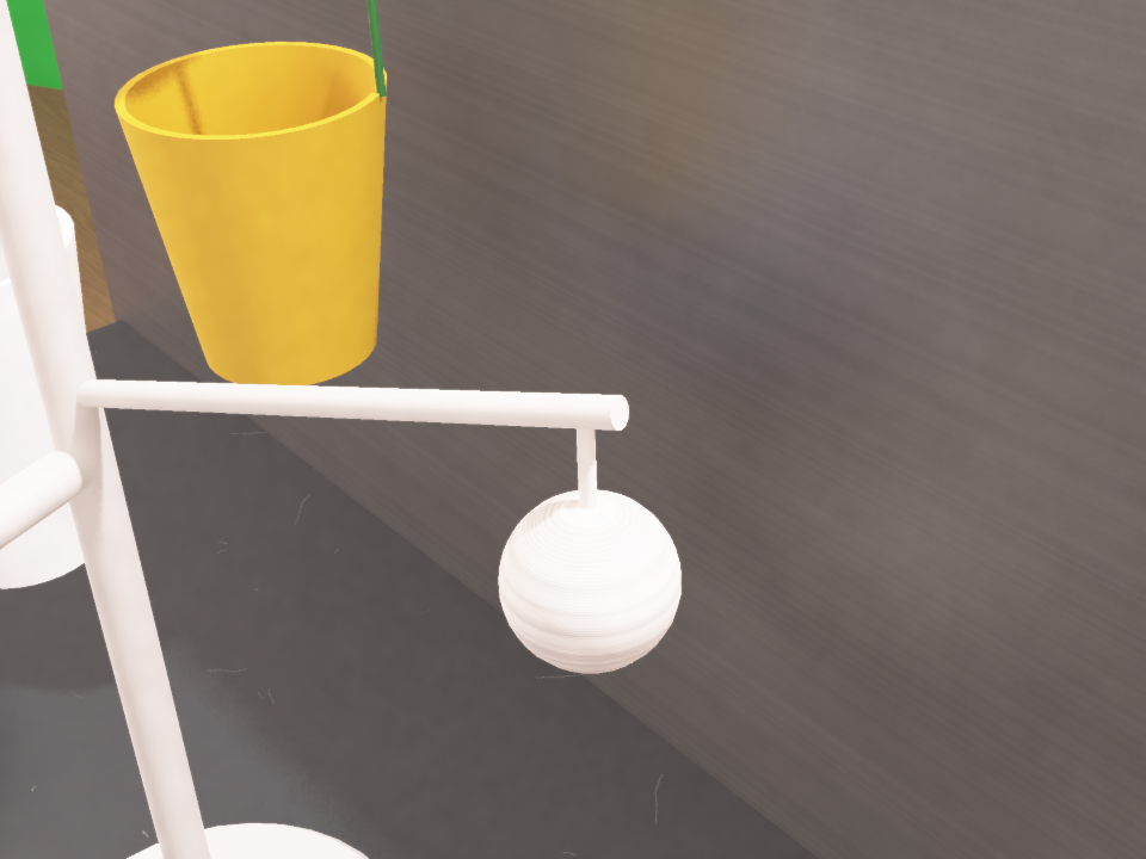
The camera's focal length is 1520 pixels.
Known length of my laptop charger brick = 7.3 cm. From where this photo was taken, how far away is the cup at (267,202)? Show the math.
Physical span ≈ 7.4 cm
Opposite edges: (166, 247), (383, 175)
Span in pixels = √((383 - 166)² + (247 - 175)²) = 229 px
Depth = focal length × physical span / span in pixels = 1520 × 7.4 / 229 = 49.1 cm
